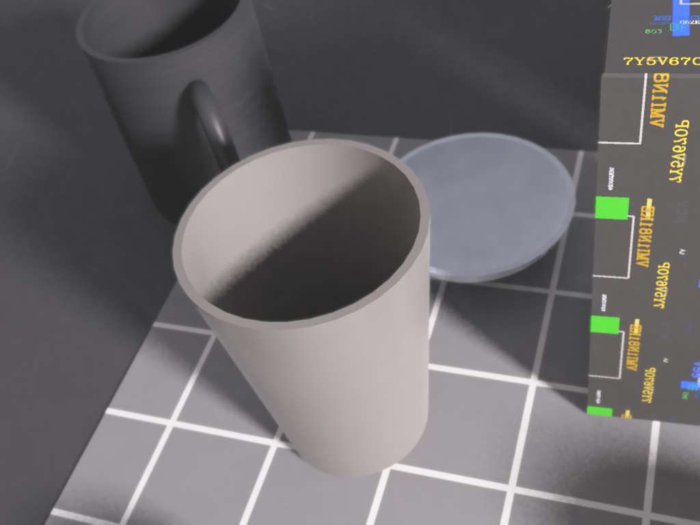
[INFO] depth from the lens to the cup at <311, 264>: 352 mm.
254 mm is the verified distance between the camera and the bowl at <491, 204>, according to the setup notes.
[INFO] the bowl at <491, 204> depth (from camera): 254 mm.
